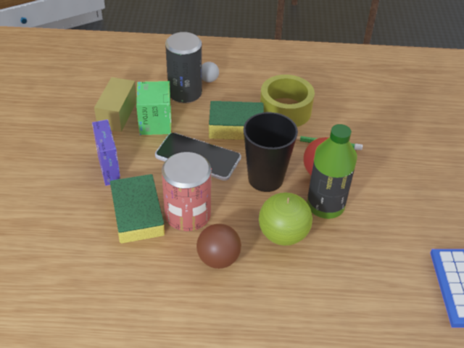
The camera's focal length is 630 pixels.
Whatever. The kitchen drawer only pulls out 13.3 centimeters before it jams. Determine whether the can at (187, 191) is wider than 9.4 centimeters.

no

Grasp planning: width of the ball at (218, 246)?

approx. 6.4 centimeters

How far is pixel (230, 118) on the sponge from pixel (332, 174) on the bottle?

approx. 25.5 centimeters

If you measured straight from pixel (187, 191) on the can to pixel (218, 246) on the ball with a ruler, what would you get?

approx. 9.3 centimeters

